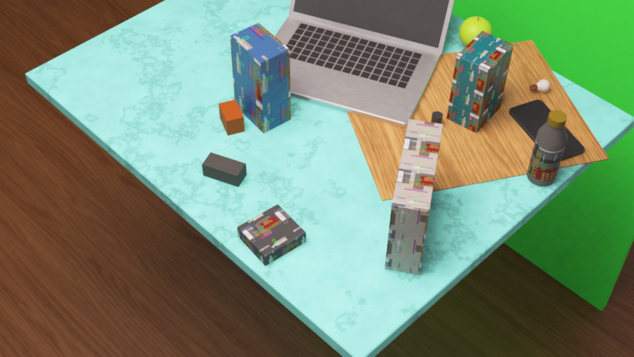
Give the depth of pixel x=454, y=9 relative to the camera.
approximately 2.29m
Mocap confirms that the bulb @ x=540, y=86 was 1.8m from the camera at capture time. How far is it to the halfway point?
0.9m
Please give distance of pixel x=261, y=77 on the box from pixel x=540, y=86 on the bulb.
approximately 0.57m
